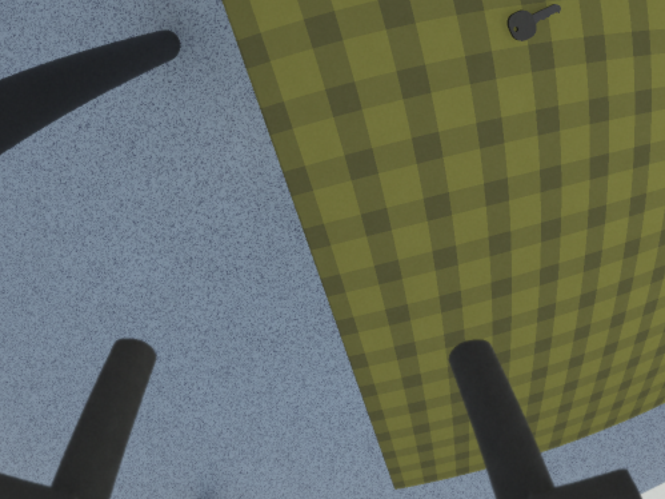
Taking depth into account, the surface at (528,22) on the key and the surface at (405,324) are 280 mm apart.
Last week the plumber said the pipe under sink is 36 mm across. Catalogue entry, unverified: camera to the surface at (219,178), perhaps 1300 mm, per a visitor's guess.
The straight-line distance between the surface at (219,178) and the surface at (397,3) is 1037 mm.
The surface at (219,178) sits 1212 mm from the camera.
